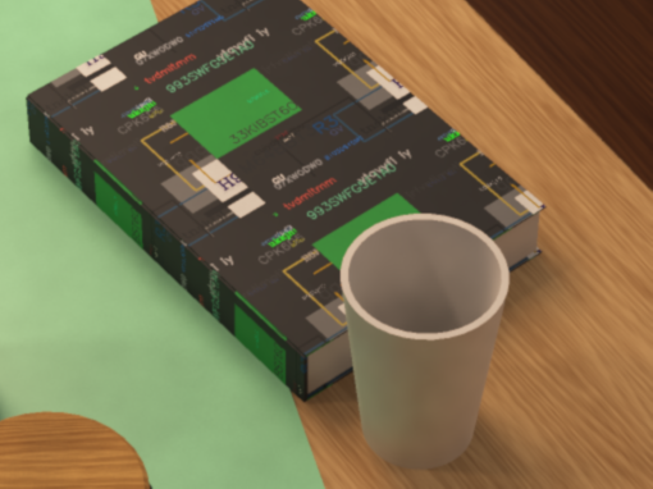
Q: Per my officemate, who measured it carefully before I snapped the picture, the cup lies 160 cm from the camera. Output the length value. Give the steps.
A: Depth ≈ 160.0 cm, as given
Edge pixels: (415, 214), (451, 462)
Size in the image = √((451 - 415)² + (462 - 214)²) = 251 px
Focal length ≈ 3150 px
Physical size = depth · size in the image / focal length = 160.0 · 251 / 3150 = 12.7 cm
